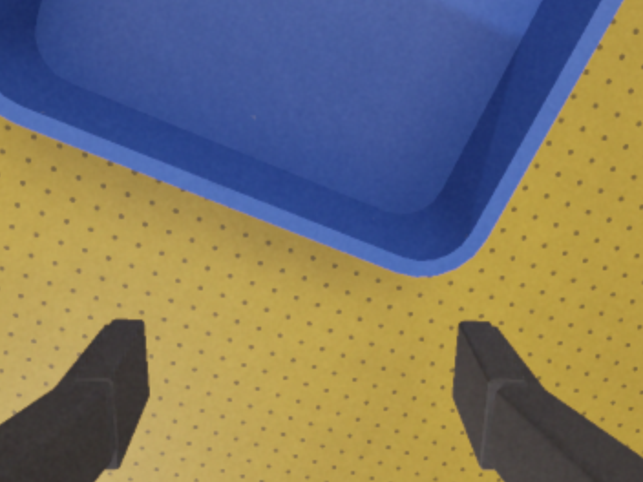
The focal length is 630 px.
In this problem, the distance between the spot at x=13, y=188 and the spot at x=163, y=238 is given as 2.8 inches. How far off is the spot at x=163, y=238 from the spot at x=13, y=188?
2.8 inches
